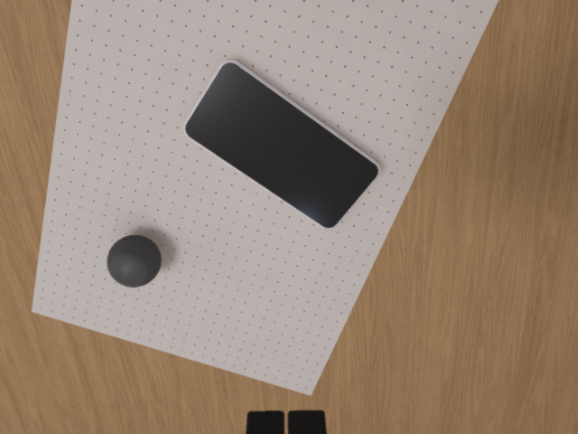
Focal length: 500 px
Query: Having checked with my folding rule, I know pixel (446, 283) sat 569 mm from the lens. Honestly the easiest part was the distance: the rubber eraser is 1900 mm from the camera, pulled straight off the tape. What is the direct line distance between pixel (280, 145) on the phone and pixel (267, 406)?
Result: I get 364 mm.
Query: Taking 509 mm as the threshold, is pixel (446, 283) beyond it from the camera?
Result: yes
